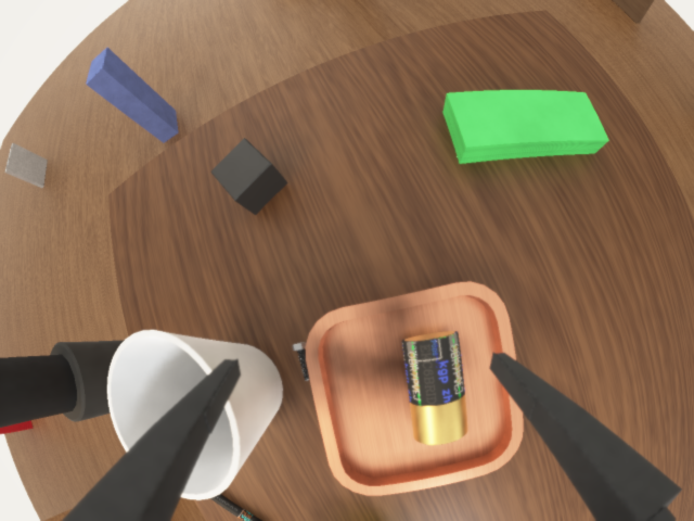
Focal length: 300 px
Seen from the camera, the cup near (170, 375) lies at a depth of 0.16 metres.
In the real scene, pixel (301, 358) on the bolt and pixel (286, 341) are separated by 0.02 metres, point to point.
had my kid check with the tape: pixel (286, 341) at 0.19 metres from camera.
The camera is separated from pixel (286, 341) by 0.19 metres.
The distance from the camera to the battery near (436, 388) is 0.14 metres.
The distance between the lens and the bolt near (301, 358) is 0.18 metres.
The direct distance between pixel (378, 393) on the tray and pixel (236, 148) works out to 0.18 metres.
